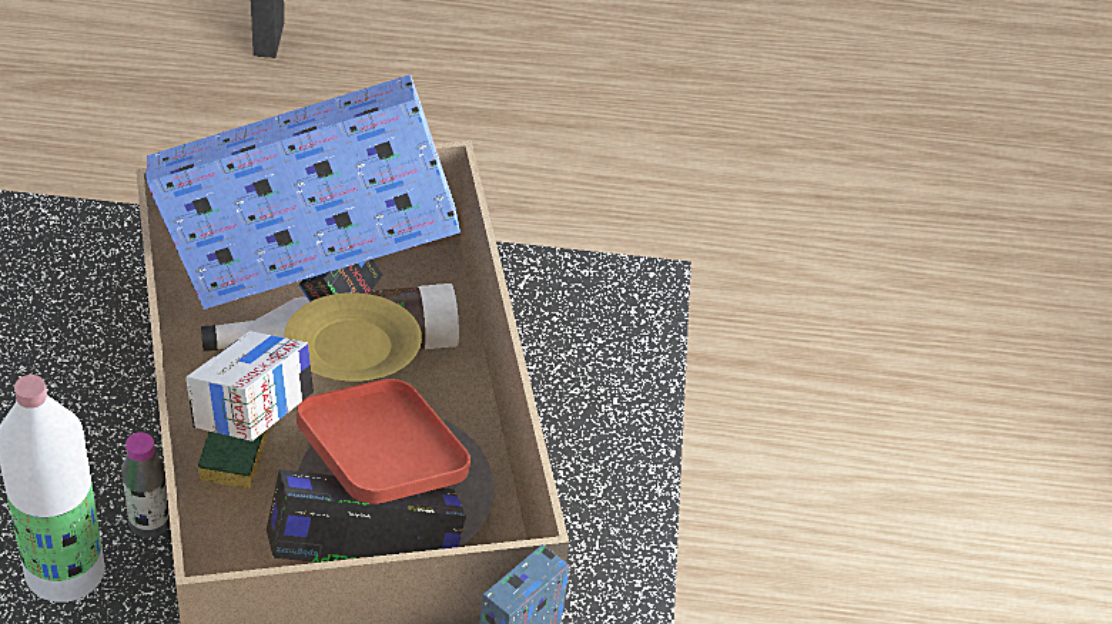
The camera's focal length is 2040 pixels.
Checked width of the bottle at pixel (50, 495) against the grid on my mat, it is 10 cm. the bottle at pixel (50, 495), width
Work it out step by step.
Physical size = 10.0 cm (from the question)
So the width is 10.0 cm.
